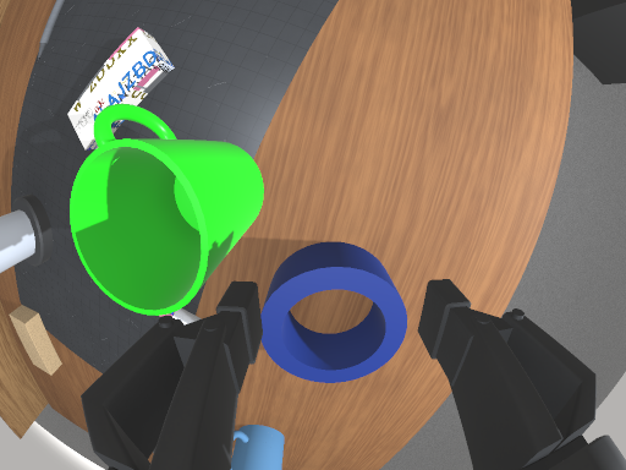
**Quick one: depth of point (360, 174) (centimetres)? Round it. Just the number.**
20

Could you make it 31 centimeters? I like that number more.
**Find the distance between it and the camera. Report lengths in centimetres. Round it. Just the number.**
20

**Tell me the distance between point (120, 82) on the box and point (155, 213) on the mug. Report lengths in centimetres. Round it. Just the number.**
11

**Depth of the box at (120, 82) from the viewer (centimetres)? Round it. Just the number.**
15

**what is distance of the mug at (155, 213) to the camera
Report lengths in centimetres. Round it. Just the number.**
17

